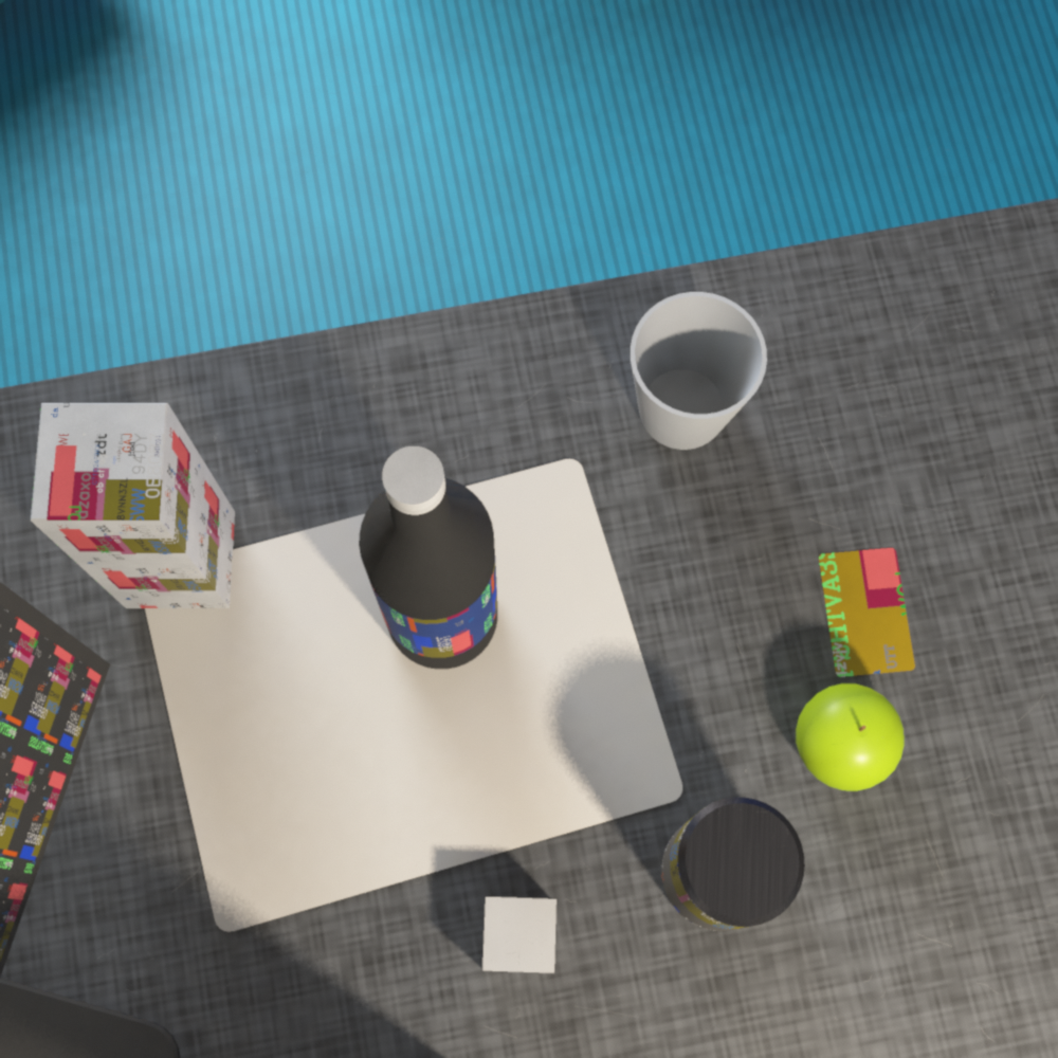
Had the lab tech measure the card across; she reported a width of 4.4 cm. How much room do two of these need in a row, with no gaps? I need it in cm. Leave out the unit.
8.8

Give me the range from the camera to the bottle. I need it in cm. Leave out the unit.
65.7

